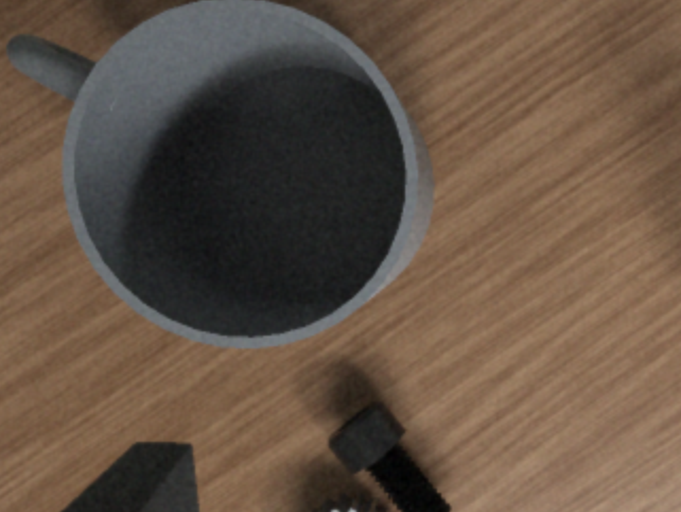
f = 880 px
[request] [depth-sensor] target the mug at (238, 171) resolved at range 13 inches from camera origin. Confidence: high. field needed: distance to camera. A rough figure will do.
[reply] No need to estimate: it's 13 inches.
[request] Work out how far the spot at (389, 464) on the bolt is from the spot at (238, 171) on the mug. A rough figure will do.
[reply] Straight line: 5 inches.
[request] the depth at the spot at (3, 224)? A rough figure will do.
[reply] 14 inches from the camera.
